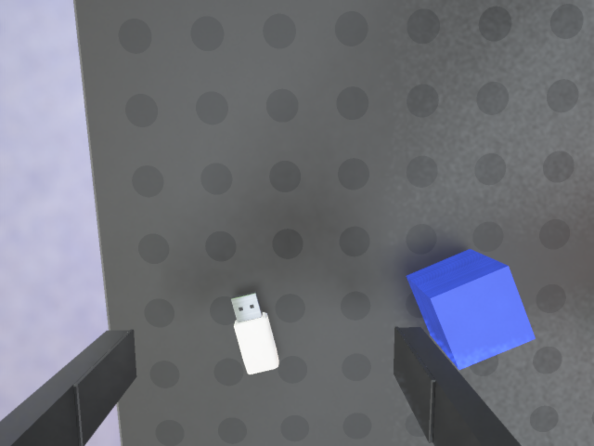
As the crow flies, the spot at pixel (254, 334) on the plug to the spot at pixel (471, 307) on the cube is 94 millimetres.
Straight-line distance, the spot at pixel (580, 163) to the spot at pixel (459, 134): 58 millimetres.
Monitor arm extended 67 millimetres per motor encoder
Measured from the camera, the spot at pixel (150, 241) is 181 millimetres away.
